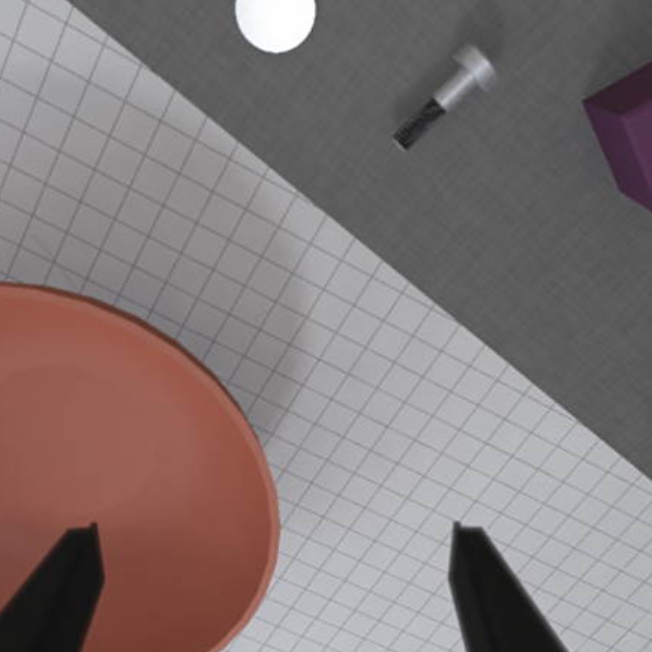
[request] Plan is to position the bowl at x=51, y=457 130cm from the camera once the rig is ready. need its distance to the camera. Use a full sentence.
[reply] The scene depth at the bowl at x=51, y=457 is 28.3cm.
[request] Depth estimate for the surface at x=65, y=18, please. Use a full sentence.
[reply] The surface at x=65, y=18 has a depth from the camera of 22.1cm.
